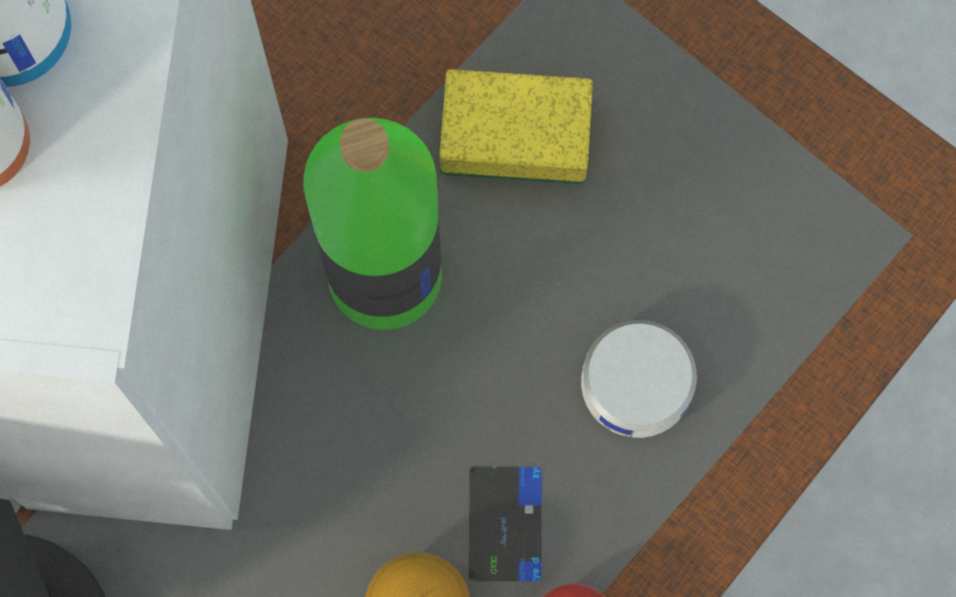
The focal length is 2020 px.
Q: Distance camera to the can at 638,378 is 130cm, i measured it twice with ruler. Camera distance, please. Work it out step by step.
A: Distance from the camera ≈ 130.0 cm (given)
There's nothing to calculate: the depth is 130.0 cm.
